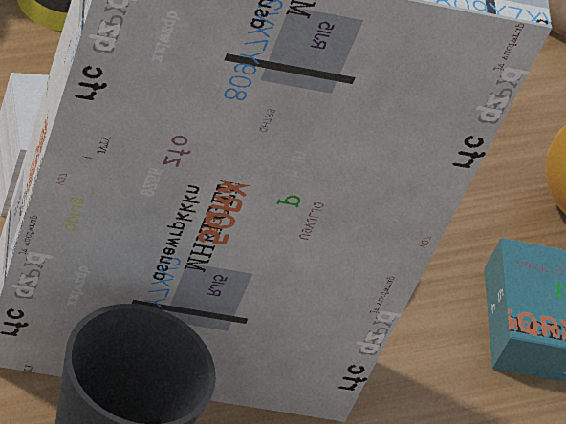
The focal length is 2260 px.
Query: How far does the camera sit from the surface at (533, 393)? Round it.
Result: about 124 cm
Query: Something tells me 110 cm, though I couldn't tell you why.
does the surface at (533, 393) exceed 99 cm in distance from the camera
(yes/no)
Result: yes
